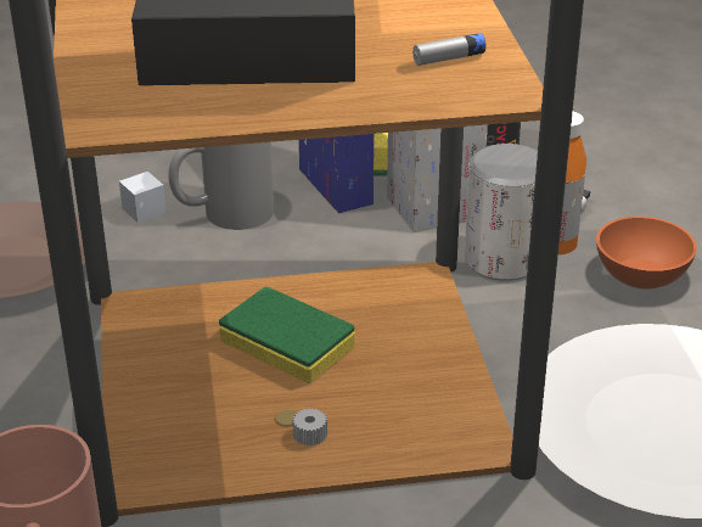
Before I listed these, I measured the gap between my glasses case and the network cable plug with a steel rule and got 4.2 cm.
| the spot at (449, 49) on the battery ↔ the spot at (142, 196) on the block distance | 50.7 cm |
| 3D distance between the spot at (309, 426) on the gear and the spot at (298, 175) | 42.9 cm |
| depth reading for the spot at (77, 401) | 96 cm |
